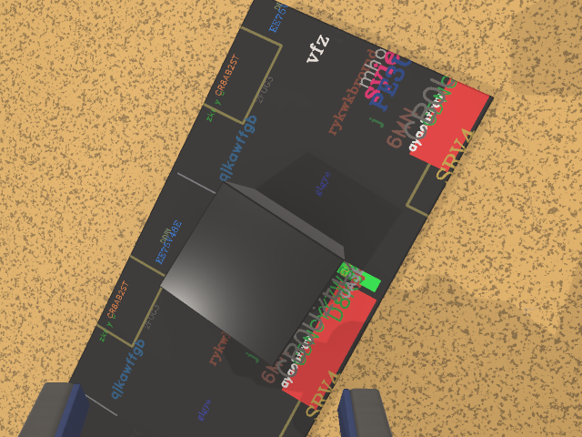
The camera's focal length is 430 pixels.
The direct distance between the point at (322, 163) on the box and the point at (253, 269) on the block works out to 5.7 cm.
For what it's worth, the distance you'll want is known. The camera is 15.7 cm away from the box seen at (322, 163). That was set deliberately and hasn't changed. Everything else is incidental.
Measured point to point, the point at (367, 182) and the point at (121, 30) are 13.7 cm apart.
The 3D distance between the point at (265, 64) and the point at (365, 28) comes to 5.2 cm.
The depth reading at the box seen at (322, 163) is 15.7 cm.
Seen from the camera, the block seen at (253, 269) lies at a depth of 11.5 cm.
